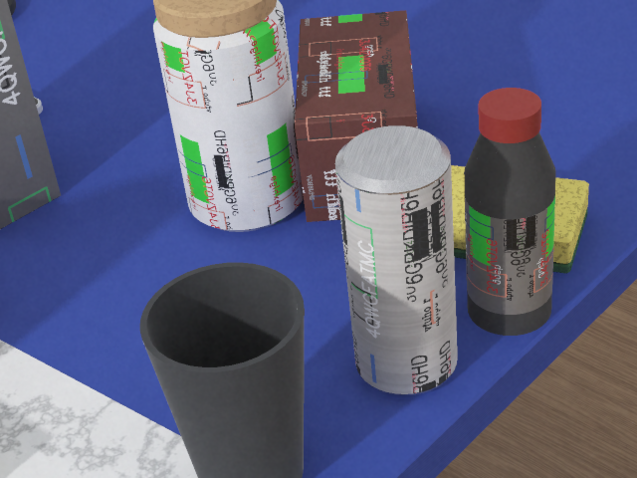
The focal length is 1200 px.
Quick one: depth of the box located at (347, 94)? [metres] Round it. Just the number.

0.71

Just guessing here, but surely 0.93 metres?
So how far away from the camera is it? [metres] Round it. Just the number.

0.71

